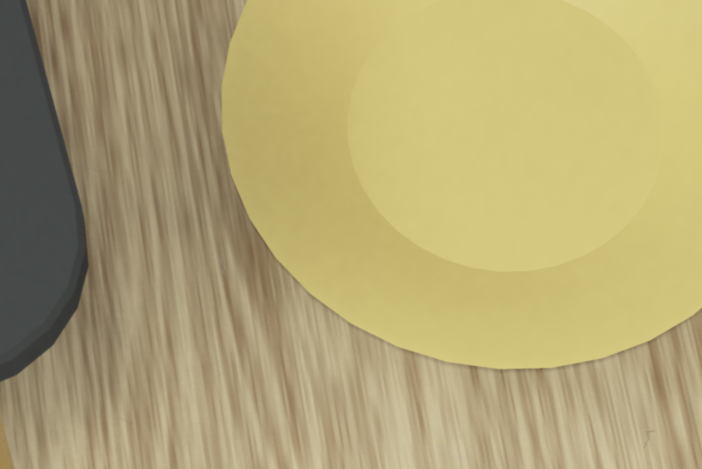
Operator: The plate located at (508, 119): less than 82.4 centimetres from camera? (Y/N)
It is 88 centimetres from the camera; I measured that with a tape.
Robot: N
